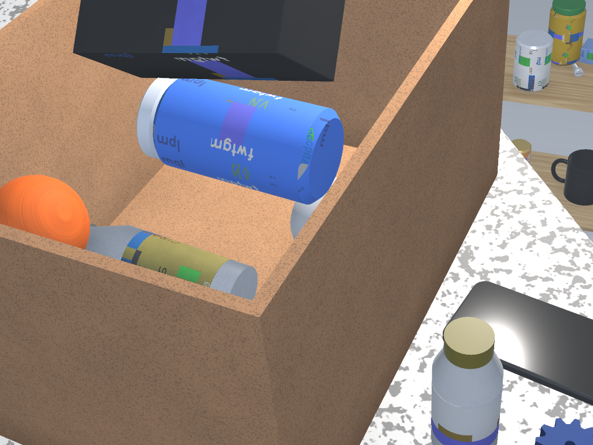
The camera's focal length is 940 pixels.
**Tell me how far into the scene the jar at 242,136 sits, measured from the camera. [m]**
0.678

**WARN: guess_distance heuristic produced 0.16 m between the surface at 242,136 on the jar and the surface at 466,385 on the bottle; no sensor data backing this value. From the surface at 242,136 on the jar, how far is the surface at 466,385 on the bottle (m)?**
0.241

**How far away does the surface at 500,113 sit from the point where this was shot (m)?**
0.786

